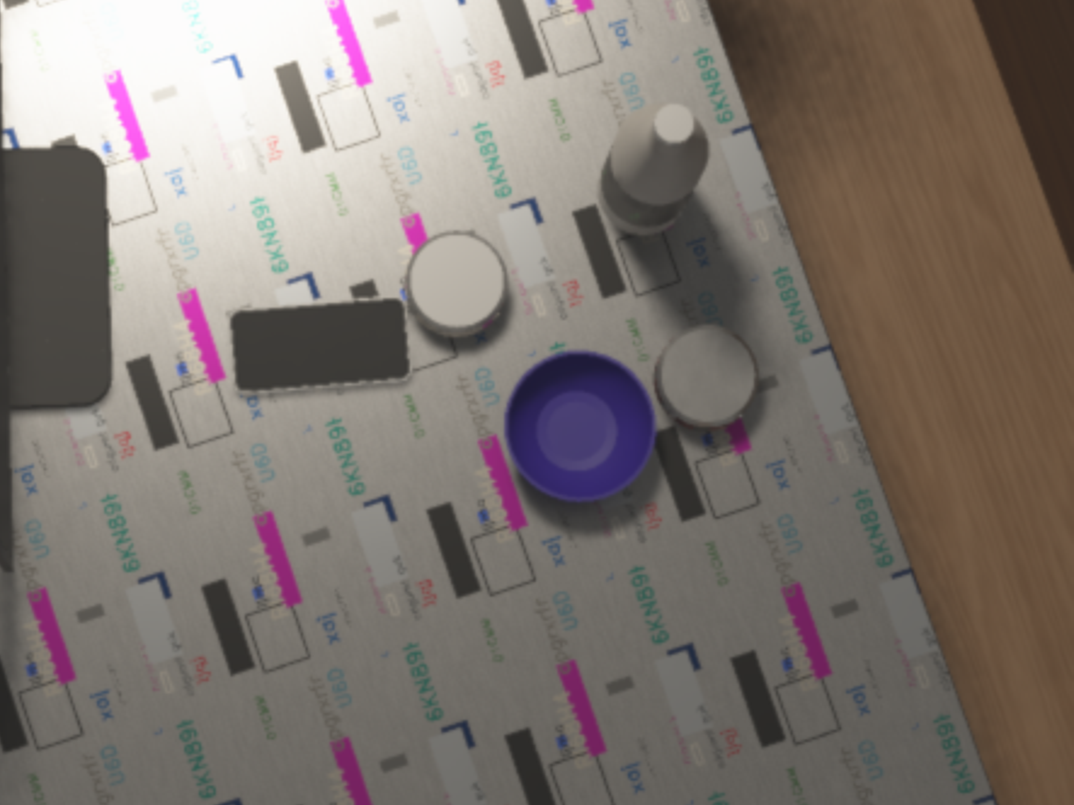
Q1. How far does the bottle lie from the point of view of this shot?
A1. 3.45m

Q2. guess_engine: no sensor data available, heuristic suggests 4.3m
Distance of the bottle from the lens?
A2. 3.45m

